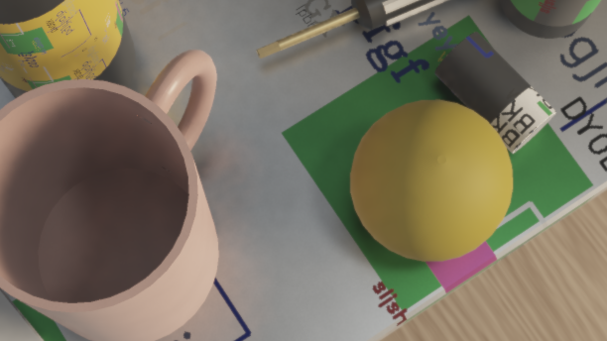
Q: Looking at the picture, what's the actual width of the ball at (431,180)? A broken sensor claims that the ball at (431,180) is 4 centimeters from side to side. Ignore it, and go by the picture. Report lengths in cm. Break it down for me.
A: Distance from the camera ≈ 44.2 cm
Opposite edges: (350, 180), (512, 180)
Apparent size = 512 - 350 = 162 px
Focal length ≈ 1110 px
Physical size = distance from the camera · apparent size / focal length = 44.2 · 162 / 1110 = 6.5 cm
